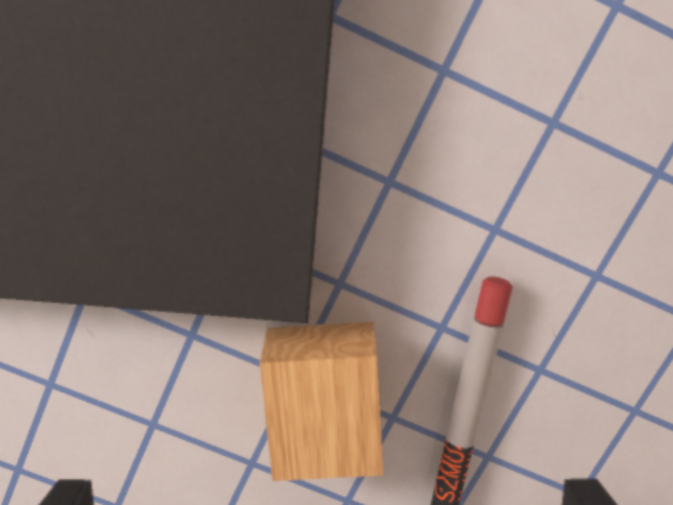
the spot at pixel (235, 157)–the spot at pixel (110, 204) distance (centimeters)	3.4
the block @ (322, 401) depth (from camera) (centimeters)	22.5
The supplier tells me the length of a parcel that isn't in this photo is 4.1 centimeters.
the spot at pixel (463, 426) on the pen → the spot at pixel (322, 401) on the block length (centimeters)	4.7
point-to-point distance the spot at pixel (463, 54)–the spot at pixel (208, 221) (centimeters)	7.9
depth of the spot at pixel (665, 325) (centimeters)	24.2
